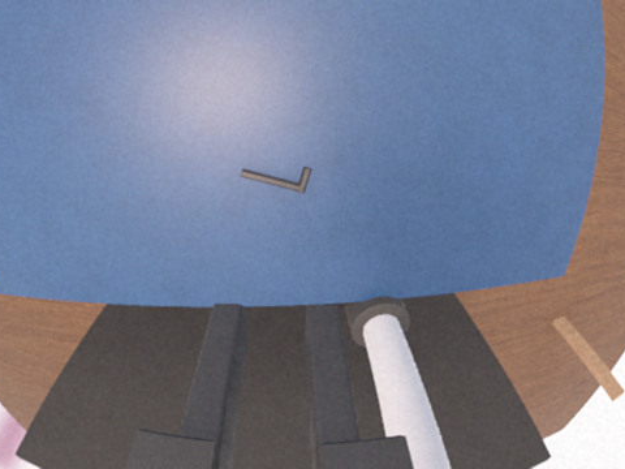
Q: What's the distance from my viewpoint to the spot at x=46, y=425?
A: The depth of the spot at x=46, y=425 is 434 millimetres.
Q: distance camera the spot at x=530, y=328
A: The range from the camera to the spot at x=530, y=328 is 1872 millimetres.
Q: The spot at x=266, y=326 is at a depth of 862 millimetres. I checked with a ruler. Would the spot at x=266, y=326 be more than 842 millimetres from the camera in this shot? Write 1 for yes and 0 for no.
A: 1
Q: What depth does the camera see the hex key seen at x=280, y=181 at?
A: The depth at the hex key seen at x=280, y=181 is 349 millimetres.
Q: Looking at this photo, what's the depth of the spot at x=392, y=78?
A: The camera sees the spot at x=392, y=78 at a depth of 312 millimetres.
